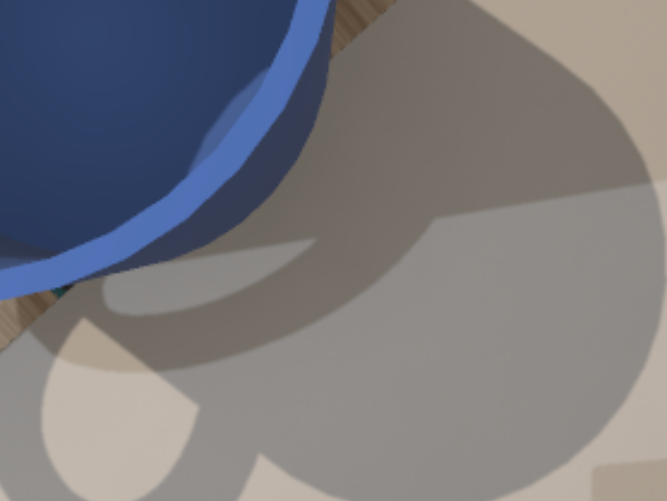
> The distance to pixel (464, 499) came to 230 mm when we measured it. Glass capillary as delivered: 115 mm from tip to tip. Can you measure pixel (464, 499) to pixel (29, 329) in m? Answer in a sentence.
It comes to 0.108 meters.
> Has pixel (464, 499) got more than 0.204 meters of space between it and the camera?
yes
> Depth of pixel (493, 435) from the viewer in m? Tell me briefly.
0.23 meters.
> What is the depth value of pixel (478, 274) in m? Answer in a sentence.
The camera is 0.229 meters from pixel (478, 274).
